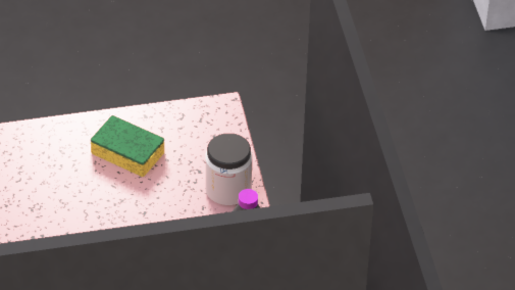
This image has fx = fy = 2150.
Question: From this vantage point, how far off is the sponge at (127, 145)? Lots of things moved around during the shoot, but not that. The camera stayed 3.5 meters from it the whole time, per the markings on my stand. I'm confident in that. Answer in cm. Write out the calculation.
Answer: Distance from the camera = 350.0 cm (given)
There's nothing to calculate: the depth is 350.0 cm.
